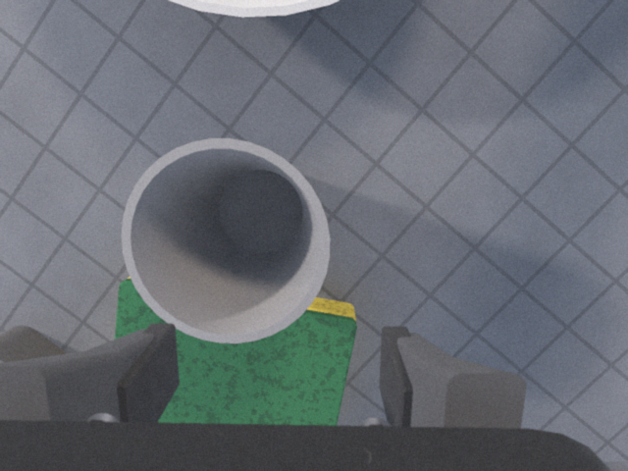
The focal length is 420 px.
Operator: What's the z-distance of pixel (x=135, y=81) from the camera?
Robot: Approx. 19.9 cm
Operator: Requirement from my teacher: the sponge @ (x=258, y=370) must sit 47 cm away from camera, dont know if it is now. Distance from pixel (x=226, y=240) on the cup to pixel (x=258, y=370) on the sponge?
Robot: Approx. 6.3 cm
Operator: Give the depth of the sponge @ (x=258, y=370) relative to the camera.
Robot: Approx. 20 cm
